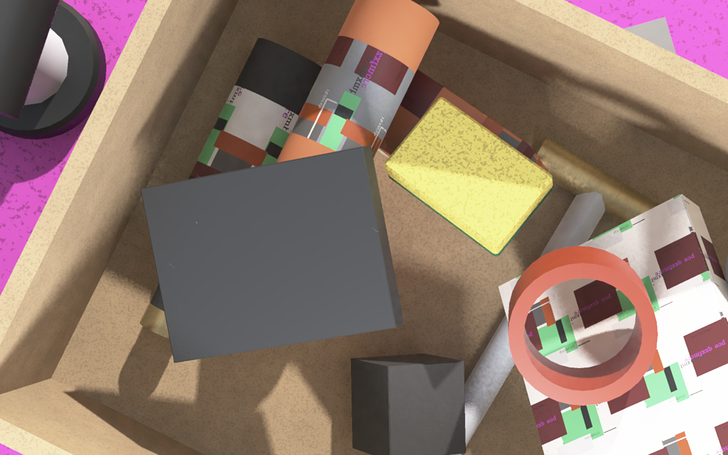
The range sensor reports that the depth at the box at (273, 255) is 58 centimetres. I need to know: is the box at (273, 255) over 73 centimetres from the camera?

no

